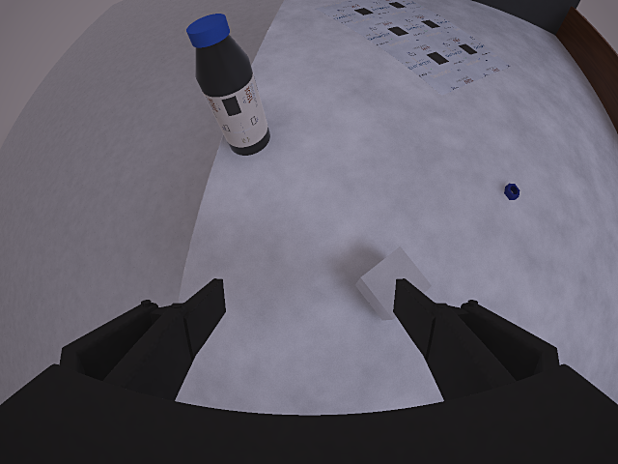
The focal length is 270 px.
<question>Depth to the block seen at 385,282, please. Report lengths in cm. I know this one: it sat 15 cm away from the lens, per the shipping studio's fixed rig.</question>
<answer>You said it's 15 cm.</answer>
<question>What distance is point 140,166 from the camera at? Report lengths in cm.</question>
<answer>110.9 cm from the camera.</answer>
